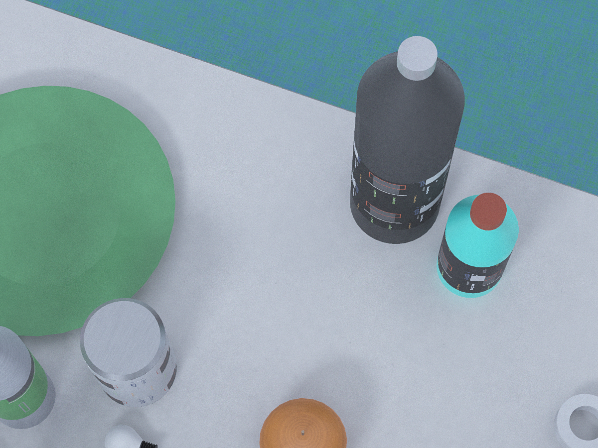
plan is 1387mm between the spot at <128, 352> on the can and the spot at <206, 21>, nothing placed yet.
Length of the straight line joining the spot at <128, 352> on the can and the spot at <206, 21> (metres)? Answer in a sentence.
I'd say 1.041 m.
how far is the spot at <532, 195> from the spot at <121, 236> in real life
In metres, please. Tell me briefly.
Around 0.401 m, point to point.
